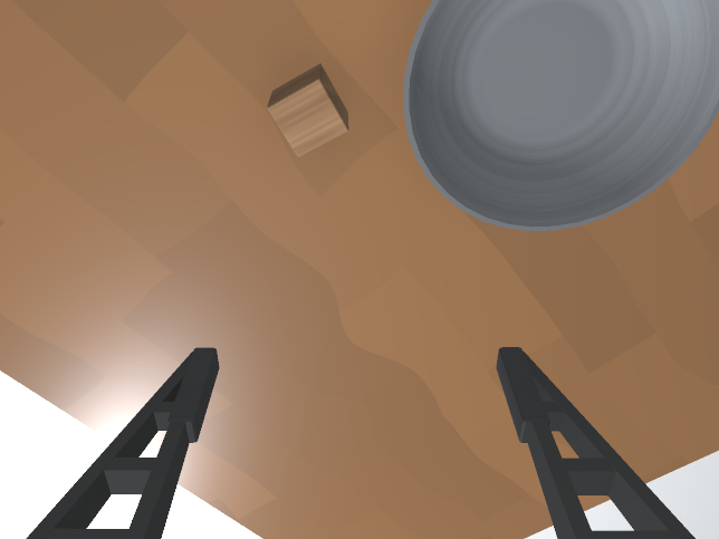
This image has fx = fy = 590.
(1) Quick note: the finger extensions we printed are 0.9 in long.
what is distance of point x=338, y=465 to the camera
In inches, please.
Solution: 20.6 in
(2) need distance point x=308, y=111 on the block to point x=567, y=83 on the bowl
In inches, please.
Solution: 5.9 in
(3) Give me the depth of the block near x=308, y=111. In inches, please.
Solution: 12.5 in
